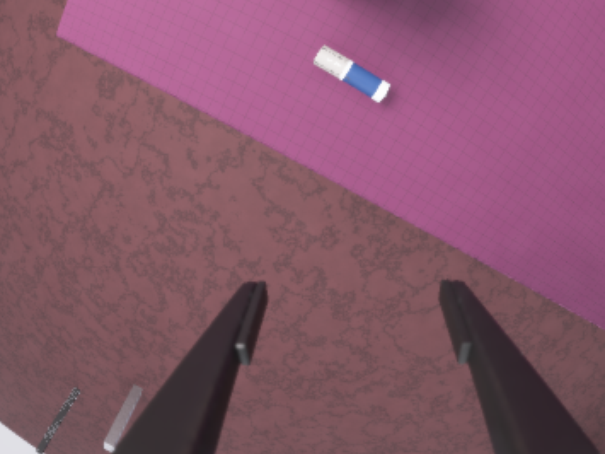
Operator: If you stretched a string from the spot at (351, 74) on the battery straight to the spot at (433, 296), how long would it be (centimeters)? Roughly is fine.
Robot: I get 124 cm.
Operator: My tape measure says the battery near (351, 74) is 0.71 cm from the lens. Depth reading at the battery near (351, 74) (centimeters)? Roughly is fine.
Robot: I think there's been a mix-up: it looks like 22 cm, not 0.71 cm.
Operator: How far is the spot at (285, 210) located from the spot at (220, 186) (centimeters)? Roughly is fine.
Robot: About 23 cm, straight-line.
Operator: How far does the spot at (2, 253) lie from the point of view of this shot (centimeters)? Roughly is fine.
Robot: Depth: 156 cm.
